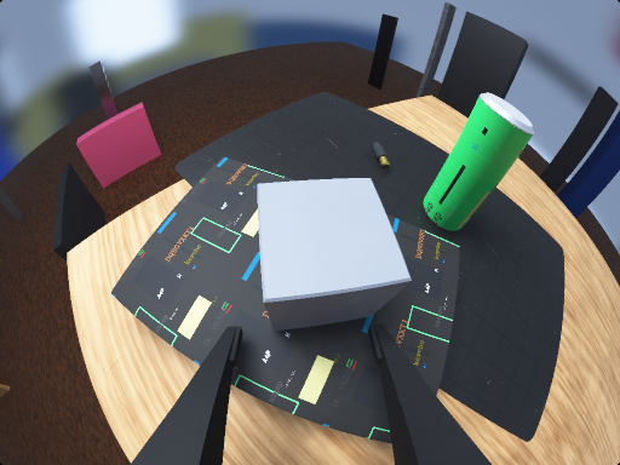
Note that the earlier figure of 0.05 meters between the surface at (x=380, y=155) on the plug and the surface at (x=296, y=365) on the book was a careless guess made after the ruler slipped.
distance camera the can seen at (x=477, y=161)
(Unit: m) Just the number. 0.15
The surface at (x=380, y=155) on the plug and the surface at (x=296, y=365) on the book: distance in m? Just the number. 0.232
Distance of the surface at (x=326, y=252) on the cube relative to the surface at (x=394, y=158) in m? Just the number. 0.234
